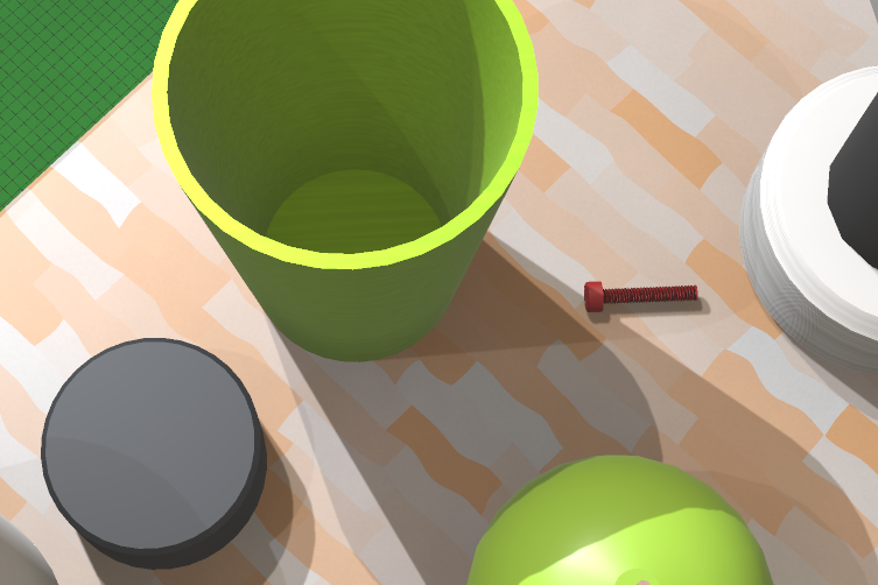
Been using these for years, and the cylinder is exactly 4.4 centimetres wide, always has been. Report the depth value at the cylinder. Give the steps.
True size ≈ 4.4 cm (your figure)
Opposite edges: (75, 371), (237, 533)
Size in pixels = √((237 − 75)² + (533 − 371)²) = 229 px
Focal length ≈ 1820 px
Depth = focal length × true size / size in pixels = 1820 × 4.4 / 229 = 35.0 cm
